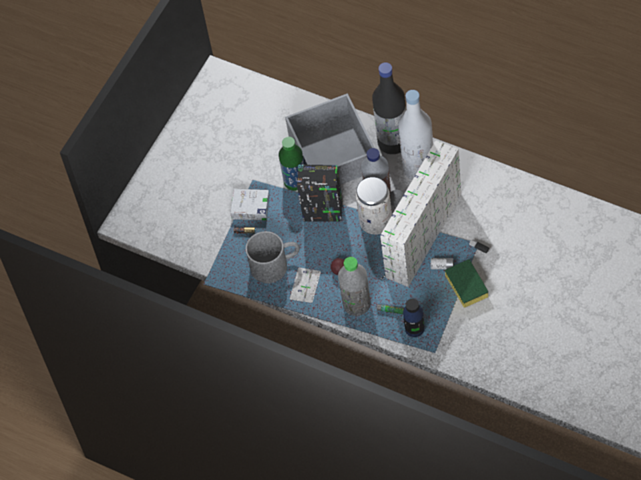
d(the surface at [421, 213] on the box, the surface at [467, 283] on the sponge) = 0.2 m
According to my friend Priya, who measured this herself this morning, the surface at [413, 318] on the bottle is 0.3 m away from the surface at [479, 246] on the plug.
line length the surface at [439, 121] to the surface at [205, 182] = 1.2 m
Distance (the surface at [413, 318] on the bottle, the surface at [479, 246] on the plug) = 0.3 m
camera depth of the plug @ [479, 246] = 5.3 m
